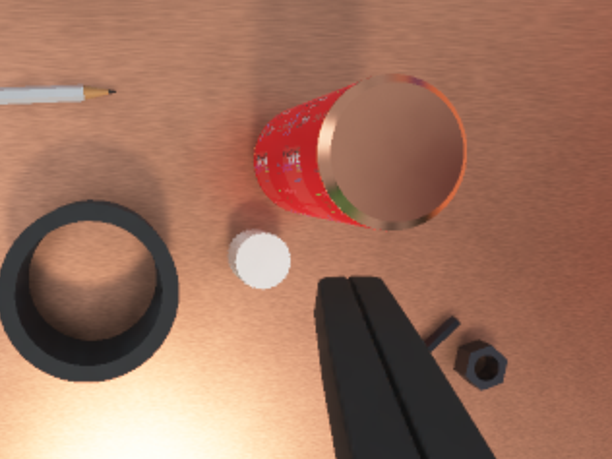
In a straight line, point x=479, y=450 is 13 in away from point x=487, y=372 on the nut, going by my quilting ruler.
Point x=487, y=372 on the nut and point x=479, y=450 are 13 in apart.
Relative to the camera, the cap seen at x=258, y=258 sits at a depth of 13 in.
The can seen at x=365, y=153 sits 10 in from the camera.
